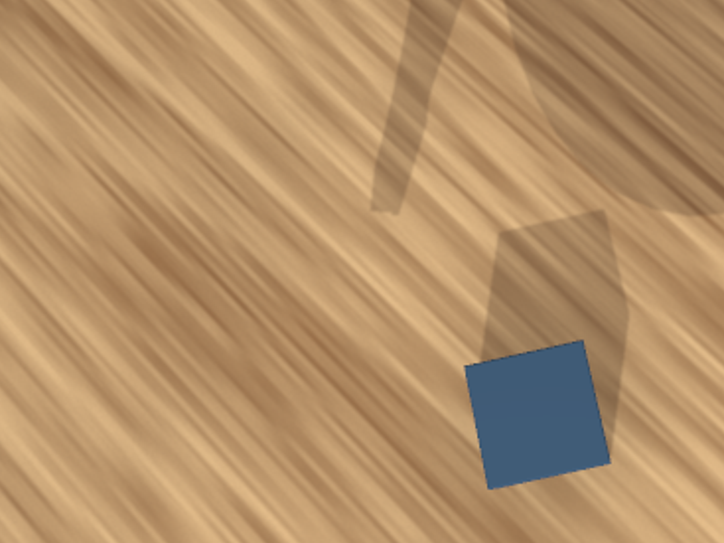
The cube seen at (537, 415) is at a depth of 18.2 cm.
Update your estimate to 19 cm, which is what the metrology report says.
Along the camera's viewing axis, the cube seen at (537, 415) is 19 cm out.
